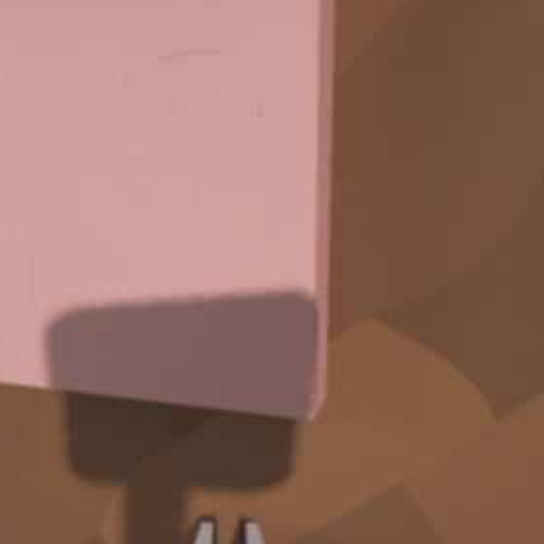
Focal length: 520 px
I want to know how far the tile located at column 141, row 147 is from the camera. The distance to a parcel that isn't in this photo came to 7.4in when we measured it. Roughly 3.3in
